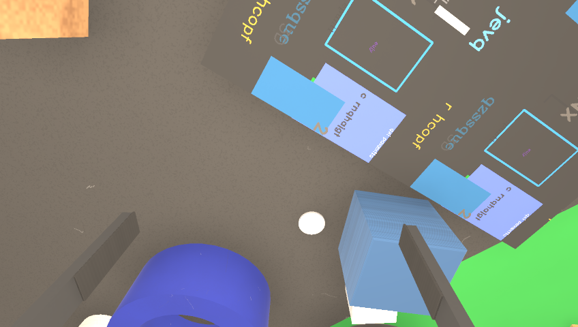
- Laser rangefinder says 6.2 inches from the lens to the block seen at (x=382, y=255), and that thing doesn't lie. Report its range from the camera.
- 6.2 inches
